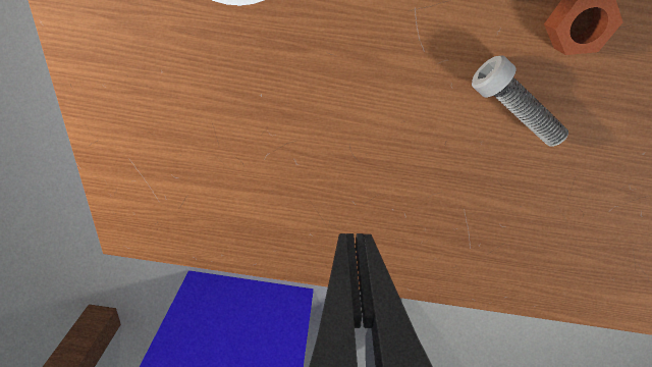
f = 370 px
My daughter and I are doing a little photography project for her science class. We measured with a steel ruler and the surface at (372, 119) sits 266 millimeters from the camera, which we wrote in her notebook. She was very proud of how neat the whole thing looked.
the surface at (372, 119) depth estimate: 266 millimeters
